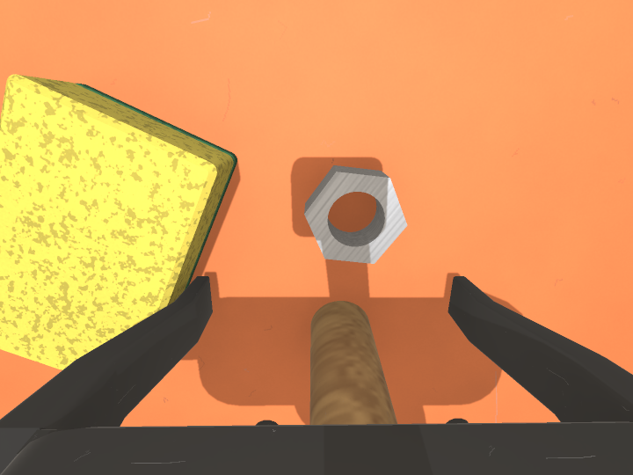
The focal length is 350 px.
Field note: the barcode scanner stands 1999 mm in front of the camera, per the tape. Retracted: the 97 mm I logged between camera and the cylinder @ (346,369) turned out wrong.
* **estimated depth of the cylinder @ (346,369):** 111 mm
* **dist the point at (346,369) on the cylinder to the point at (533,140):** 109 mm
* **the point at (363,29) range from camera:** 118 mm
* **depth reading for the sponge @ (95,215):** 105 mm
